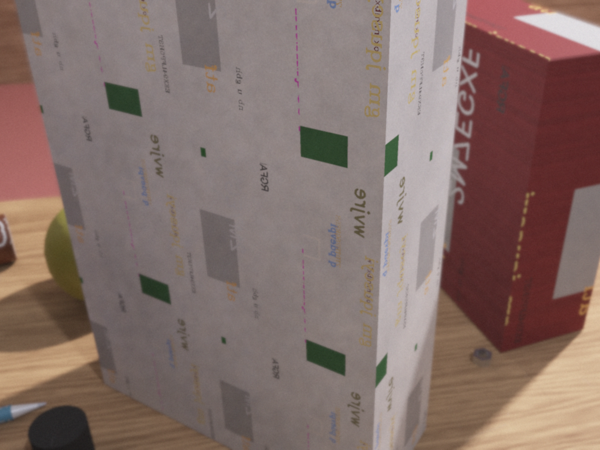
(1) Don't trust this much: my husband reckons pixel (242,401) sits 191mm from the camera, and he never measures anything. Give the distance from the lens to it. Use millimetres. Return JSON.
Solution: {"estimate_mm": 300}
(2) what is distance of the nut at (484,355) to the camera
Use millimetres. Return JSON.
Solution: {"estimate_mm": 372}
